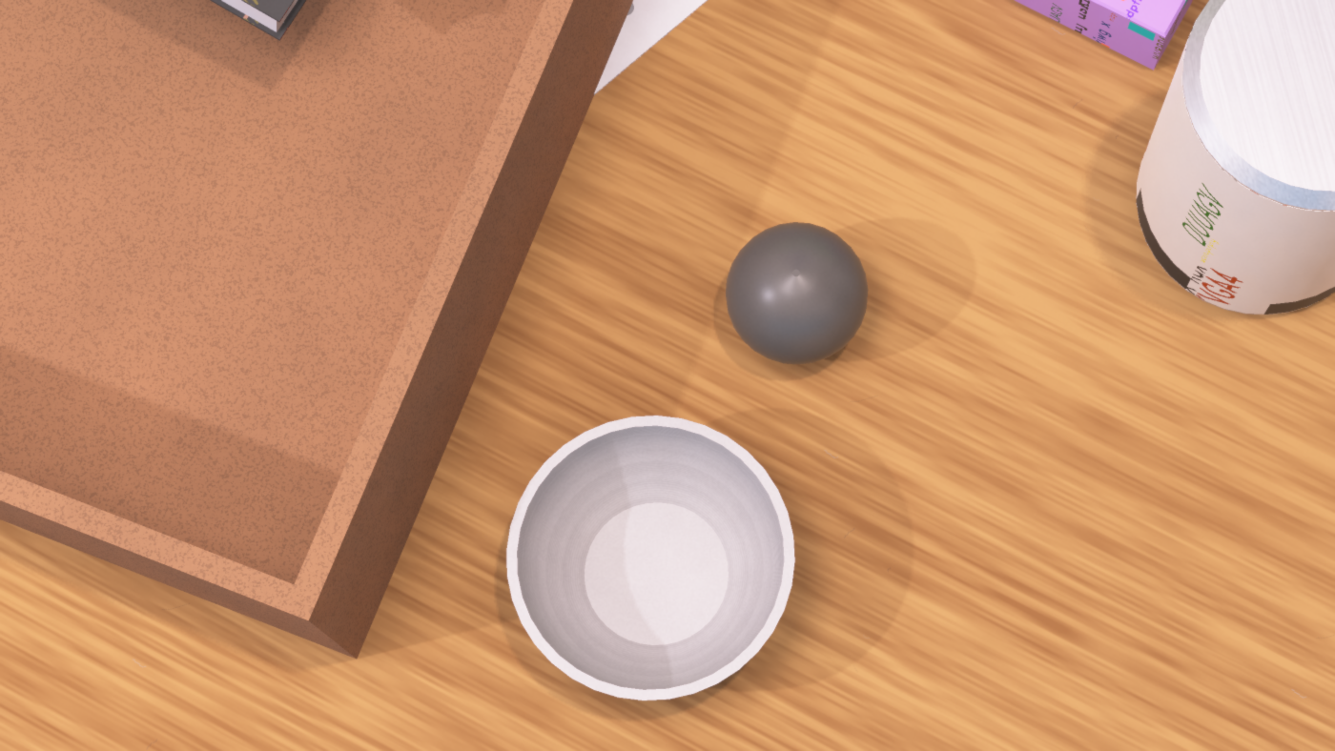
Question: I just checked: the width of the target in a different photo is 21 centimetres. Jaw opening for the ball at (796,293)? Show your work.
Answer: Distance from the camera ≈ 74.7 cm
Endpoints: (726, 293), (867, 293)
Size in the image = 867 - 726 = 141 px
Focal length ≈ 2520 px
True size = distance from the camera * size in the image / focal length = 74.7 * 141 / 2520 = 4.2 cm
